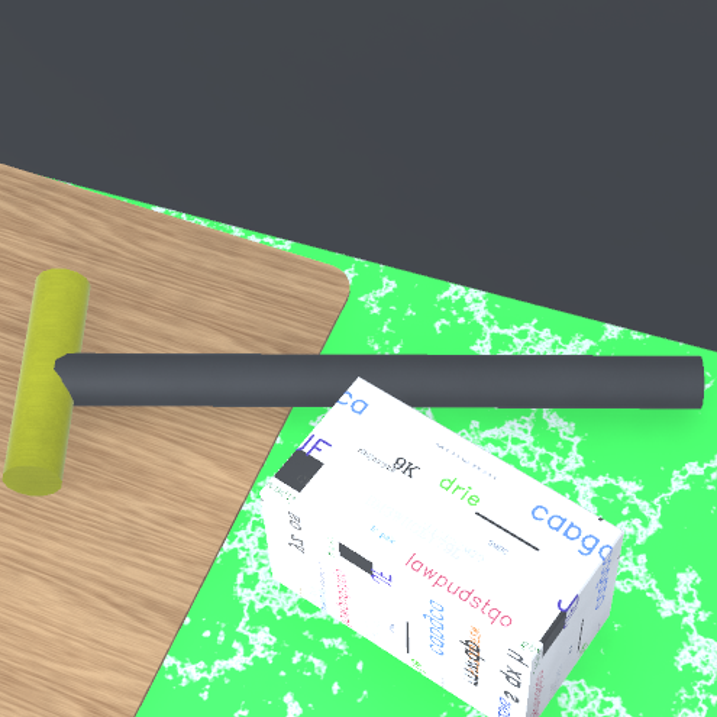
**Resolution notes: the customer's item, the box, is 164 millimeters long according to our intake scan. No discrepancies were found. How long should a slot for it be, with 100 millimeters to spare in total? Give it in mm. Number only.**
264

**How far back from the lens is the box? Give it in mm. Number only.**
797

